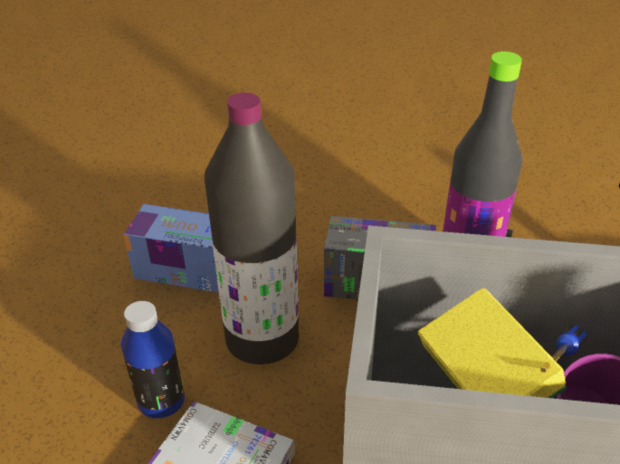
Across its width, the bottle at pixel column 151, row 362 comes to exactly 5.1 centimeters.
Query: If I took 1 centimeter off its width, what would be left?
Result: Going by the figure you gave, it's 4.1 centimeters.
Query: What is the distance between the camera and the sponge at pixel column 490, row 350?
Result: 63.3 centimeters from the camera.
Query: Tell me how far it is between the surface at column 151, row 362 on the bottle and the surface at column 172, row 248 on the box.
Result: 21.1 centimeters
